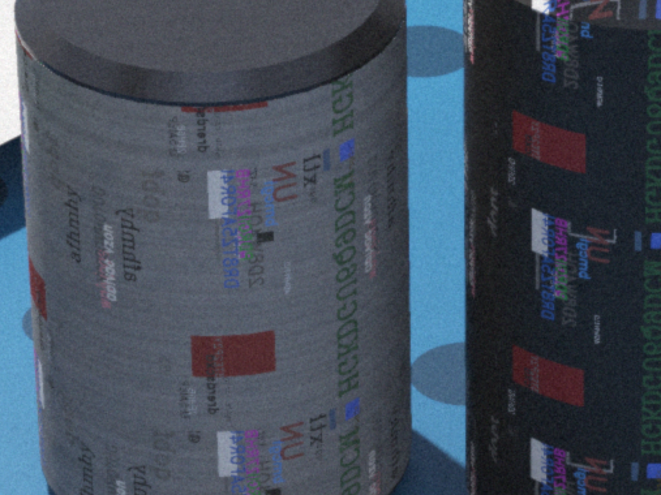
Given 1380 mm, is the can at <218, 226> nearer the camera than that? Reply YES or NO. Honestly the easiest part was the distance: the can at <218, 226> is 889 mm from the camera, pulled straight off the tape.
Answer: YES
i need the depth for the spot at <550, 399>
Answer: Along the camera's viewing axis, the spot at <550, 399> is 900 mm out.
